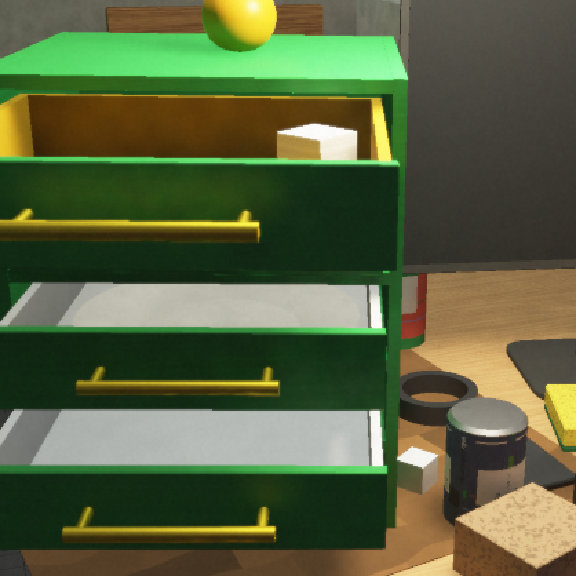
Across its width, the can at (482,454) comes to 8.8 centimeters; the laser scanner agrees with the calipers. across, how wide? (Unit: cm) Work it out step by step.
True size ≈ 8.8 cm (your figure)
No estimate is needed, so the answer is 8.8 cm.
